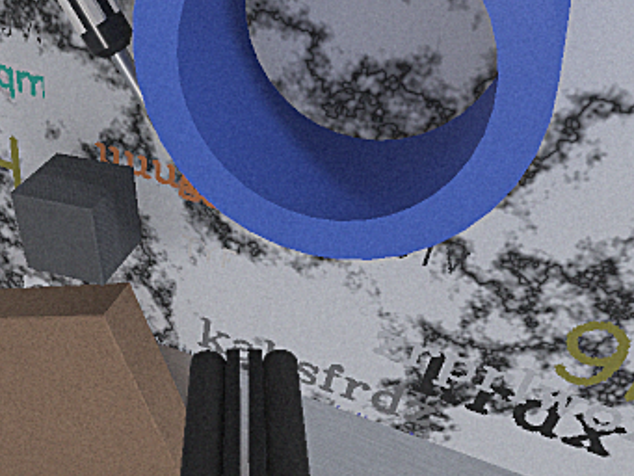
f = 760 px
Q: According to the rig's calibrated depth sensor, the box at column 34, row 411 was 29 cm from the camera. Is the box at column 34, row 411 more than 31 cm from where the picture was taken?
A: no
